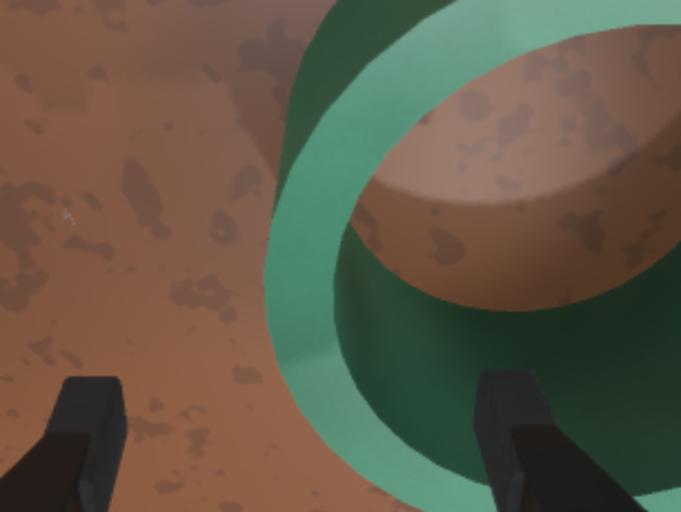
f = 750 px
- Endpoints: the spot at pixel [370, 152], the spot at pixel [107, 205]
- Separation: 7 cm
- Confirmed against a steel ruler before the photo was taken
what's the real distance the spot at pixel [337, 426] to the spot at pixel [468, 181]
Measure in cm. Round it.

~5 cm

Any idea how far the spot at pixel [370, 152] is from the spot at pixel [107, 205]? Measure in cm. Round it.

7 cm

